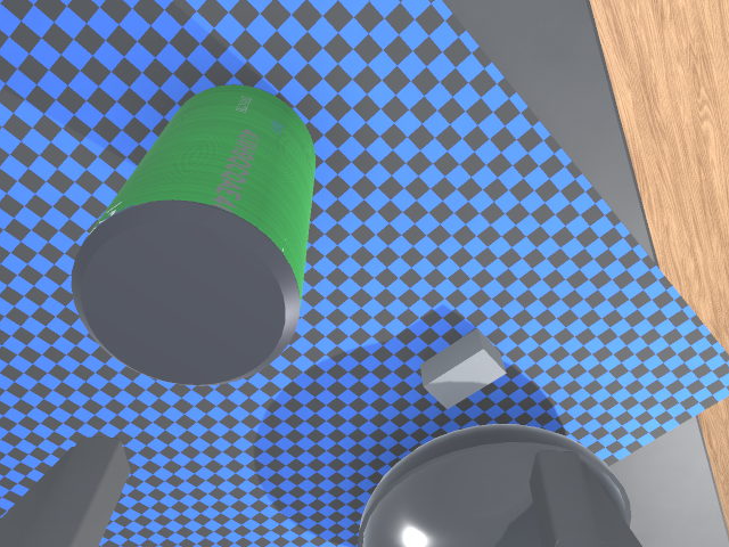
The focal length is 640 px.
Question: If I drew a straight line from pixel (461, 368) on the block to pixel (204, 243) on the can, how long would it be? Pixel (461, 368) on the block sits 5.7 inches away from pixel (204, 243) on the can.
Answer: 5.7 inches

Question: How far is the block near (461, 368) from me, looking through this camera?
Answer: 9.8 inches

